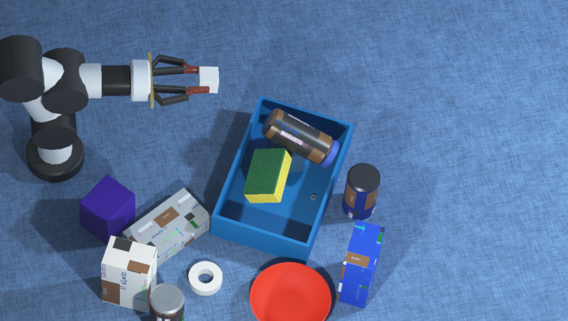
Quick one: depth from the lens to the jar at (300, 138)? 4.08 meters.
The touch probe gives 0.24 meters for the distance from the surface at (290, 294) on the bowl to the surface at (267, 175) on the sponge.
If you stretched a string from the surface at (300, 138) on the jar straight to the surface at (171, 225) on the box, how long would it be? 0.31 meters.
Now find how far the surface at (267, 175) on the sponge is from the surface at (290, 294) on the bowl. 0.24 meters.
